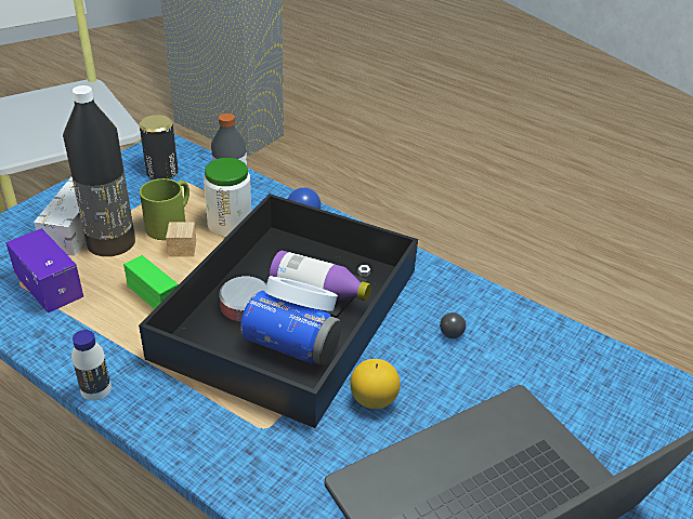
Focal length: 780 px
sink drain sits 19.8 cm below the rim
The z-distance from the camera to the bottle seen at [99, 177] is 130.9 cm.
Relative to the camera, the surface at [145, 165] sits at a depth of 160.3 cm.
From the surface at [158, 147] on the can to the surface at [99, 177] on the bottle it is 26.7 cm.
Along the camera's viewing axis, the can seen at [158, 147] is 155.8 cm out.
